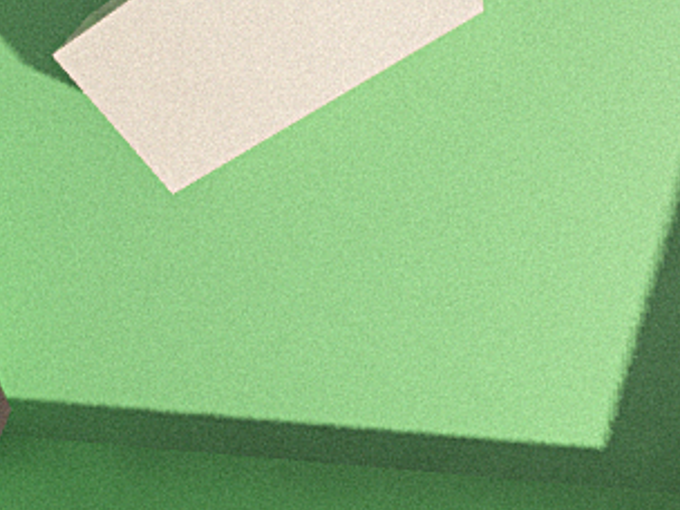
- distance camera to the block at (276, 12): 141 mm
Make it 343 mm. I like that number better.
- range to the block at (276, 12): 141 mm
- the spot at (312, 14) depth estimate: 141 mm
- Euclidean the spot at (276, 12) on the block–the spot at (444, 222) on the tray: 62 mm
